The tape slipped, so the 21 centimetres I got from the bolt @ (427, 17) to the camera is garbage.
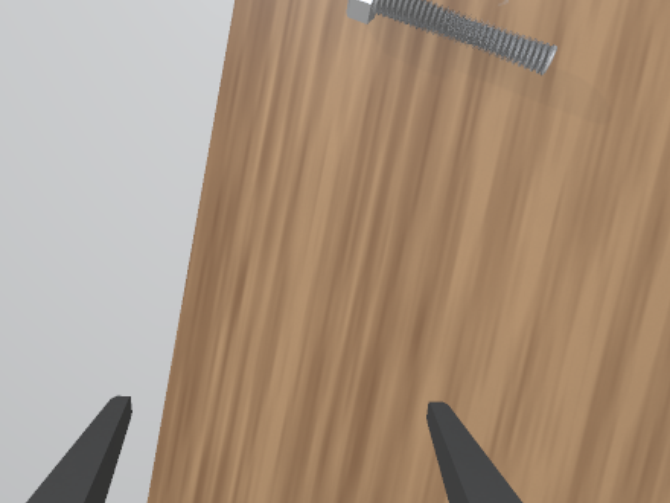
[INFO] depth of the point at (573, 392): 19.9 centimetres
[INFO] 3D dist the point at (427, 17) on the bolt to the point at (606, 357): 12.4 centimetres
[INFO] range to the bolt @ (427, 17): 18 centimetres
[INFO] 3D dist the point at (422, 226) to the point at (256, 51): 8.6 centimetres
